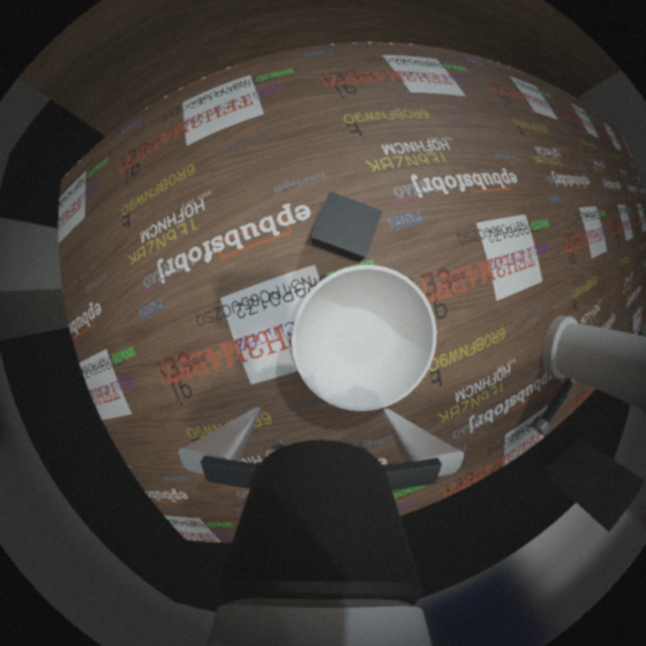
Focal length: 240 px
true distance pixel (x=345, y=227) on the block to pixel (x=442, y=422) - 232 mm
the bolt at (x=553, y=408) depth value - 227 mm
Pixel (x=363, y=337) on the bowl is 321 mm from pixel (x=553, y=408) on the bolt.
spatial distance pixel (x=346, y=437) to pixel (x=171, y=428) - 208 mm
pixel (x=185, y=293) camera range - 218 mm
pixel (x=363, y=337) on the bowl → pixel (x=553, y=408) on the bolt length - 321 mm
